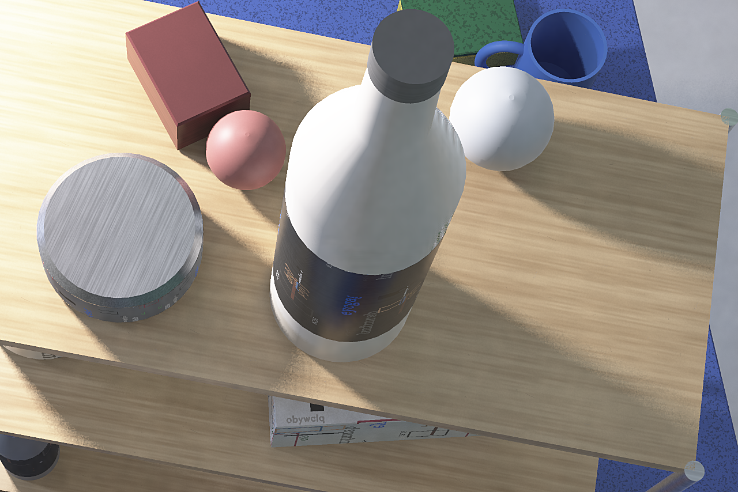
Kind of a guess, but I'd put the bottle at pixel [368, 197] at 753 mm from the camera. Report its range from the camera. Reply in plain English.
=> The bottle at pixel [368, 197] sits about 658 mm away.
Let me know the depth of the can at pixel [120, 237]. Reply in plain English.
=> It's about 828 mm away.
